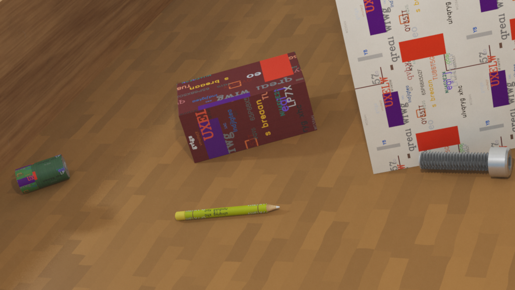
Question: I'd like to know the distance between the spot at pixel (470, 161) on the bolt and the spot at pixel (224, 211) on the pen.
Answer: ~269 mm

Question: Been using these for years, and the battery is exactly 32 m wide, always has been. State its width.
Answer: That 32 m doesn't fit this picture. I'd estimate 32 mm.

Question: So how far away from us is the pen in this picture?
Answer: Approximately 990 mm.

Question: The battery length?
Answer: Approximately 64 mm.

